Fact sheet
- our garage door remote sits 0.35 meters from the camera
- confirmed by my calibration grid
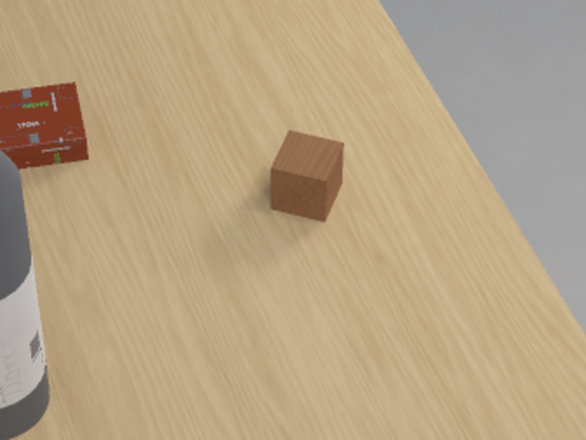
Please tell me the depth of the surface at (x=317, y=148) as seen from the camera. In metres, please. ~1.55 meters
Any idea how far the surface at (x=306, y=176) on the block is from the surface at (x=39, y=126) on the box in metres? ~0.25 meters
